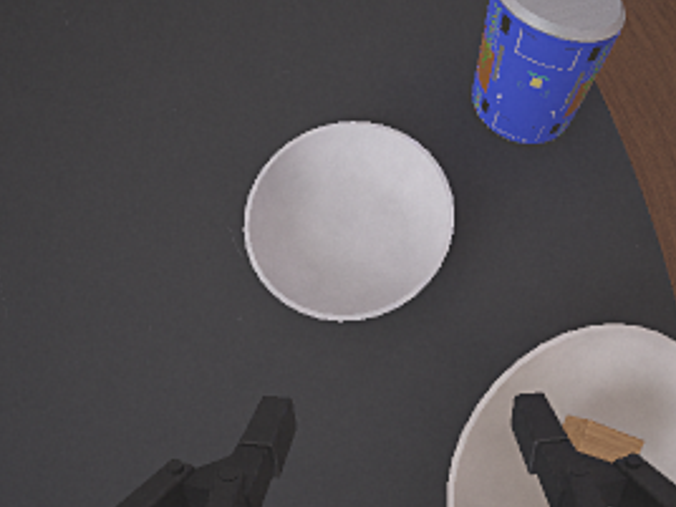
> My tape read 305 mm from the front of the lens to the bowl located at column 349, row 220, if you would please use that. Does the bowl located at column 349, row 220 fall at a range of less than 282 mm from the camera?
No
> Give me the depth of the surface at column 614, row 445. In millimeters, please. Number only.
195
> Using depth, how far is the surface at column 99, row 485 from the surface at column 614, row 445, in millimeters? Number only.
379
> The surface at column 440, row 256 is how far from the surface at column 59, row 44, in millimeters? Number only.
560
